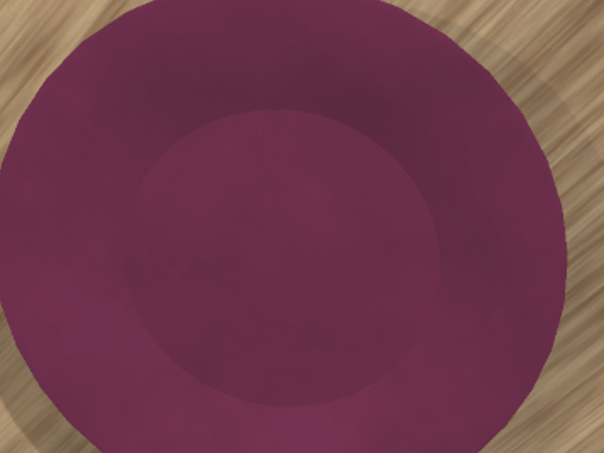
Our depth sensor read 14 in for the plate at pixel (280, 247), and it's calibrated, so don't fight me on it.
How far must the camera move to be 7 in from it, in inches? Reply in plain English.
That comes to 7 in.
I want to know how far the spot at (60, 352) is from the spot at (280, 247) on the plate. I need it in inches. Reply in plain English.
It comes to 4.3 in.
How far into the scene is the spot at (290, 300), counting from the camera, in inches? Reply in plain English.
The depth is 14.3 in.
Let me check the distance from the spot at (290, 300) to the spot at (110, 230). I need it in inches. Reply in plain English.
Straight line: 3.3 in.
